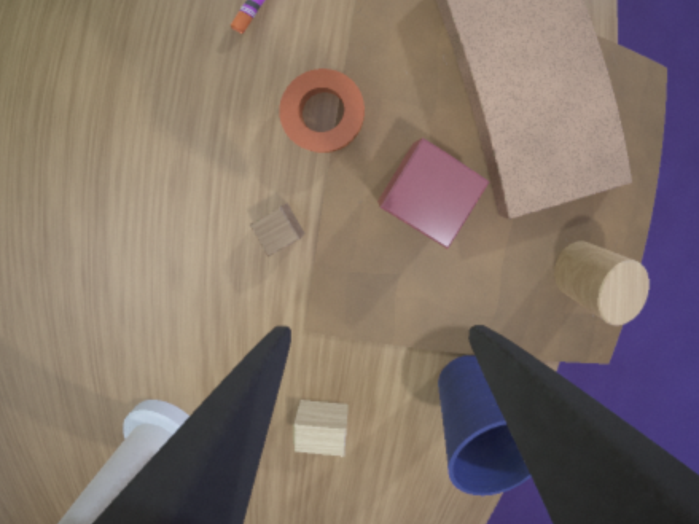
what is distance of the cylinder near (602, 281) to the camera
8.6 inches
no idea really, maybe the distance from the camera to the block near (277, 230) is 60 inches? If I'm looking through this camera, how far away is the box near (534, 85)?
9.1 inches
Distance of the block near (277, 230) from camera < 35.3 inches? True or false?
true
